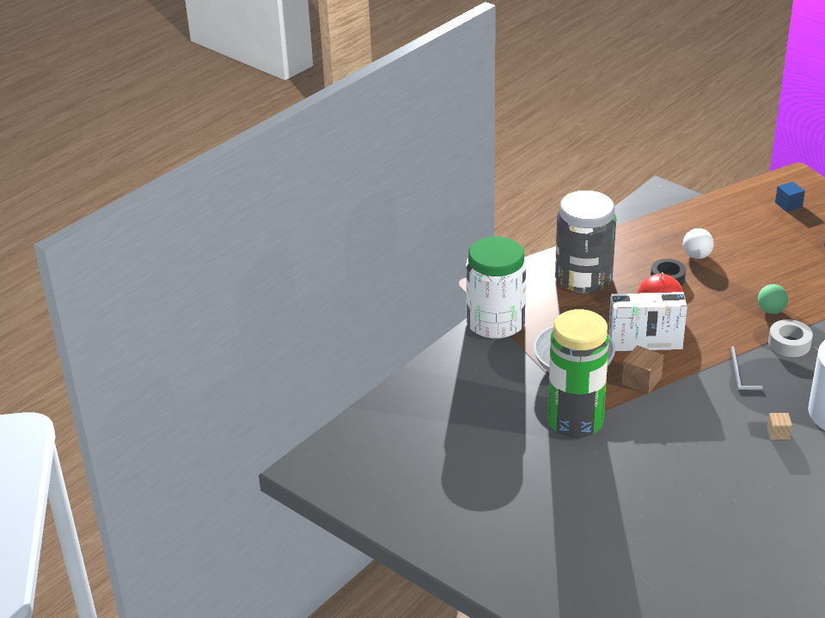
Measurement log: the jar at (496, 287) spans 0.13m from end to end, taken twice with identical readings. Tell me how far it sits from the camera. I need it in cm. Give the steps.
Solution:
Physical size = 13.0 cm, as given
Edge pixels: (496, 237), (496, 338)
Size in pixels = 338 − 237 = 101 px
Focal length ≈ 1450 px
Distance = focal length × physical size ÷ size in pixels = 1450 × 13.0 ÷ 101 = 186.6 cm
